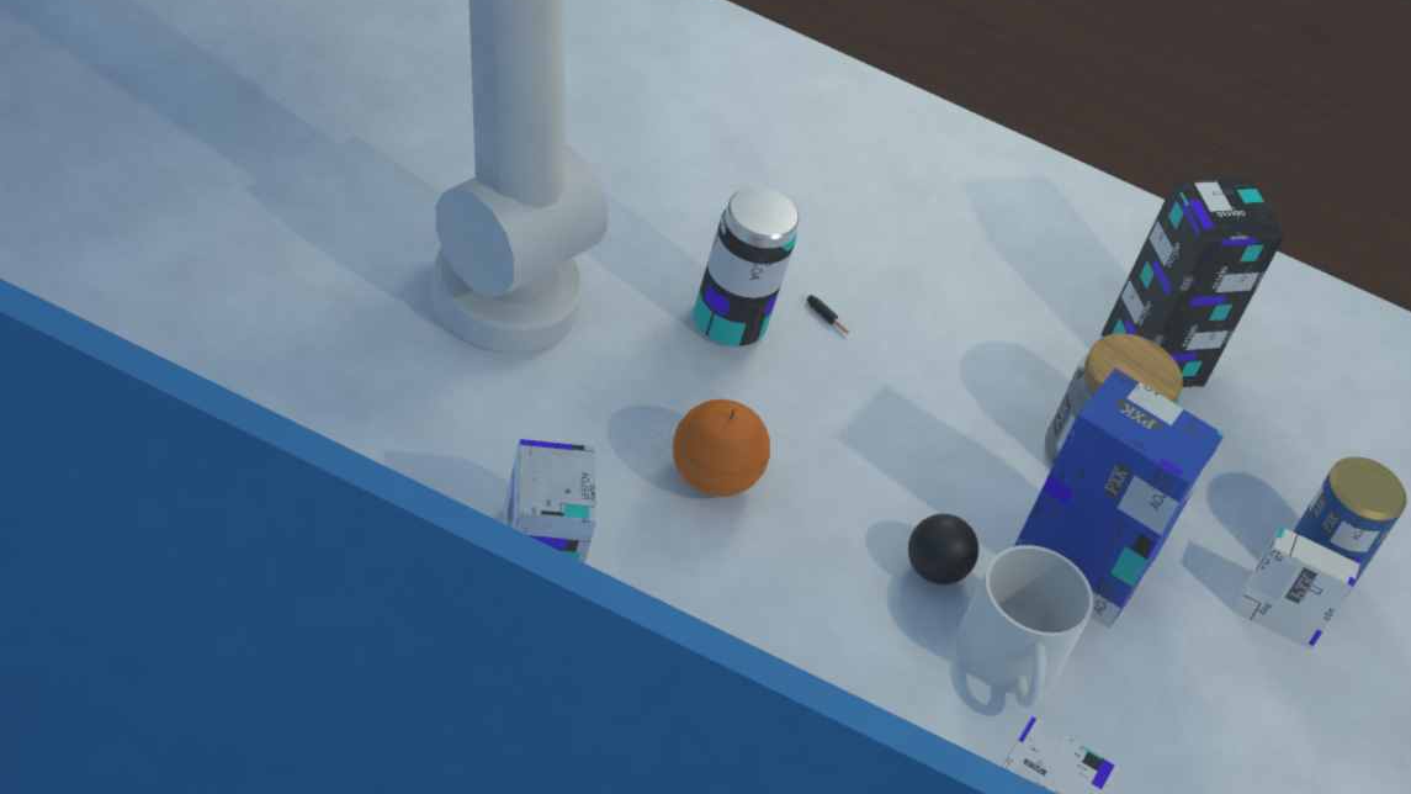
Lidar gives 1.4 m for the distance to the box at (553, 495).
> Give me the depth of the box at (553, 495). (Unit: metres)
1.4 m
